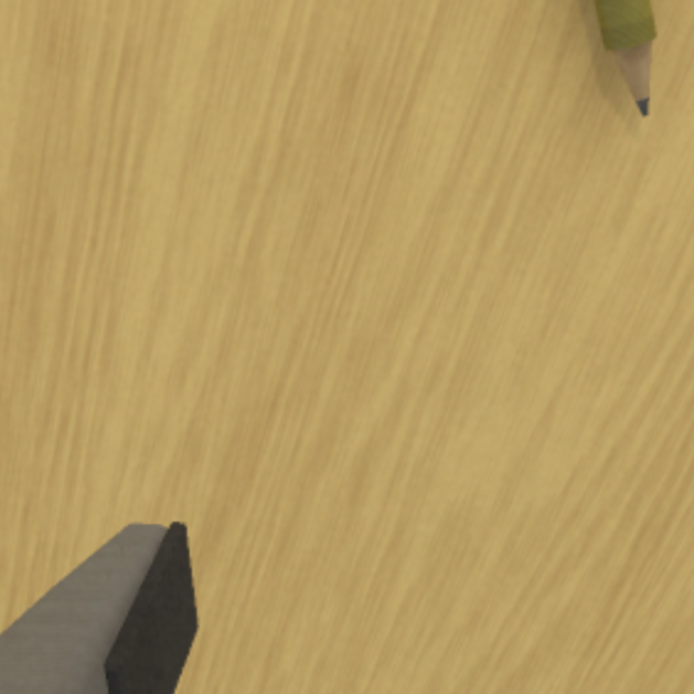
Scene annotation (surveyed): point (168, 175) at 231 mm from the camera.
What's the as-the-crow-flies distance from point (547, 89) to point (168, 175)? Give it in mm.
around 97 mm

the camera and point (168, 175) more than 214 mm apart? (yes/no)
yes

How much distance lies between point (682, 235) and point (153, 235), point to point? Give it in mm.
around 137 mm

